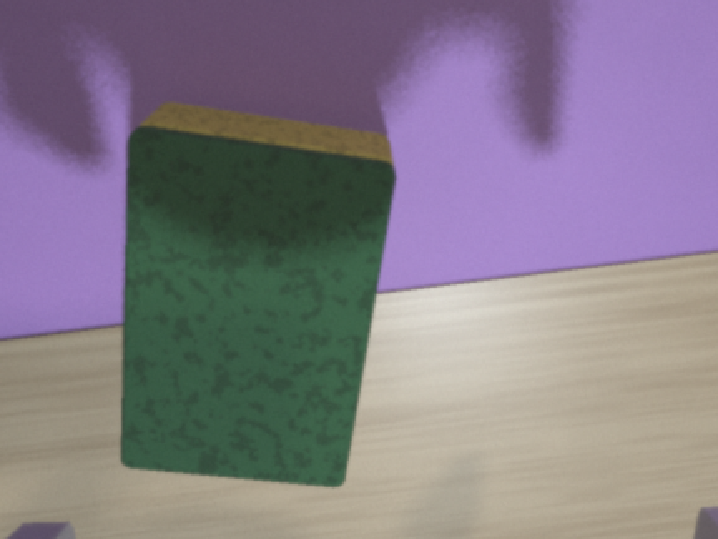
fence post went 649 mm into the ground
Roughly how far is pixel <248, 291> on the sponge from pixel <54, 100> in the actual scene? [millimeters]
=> 67
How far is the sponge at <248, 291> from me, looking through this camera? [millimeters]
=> 176
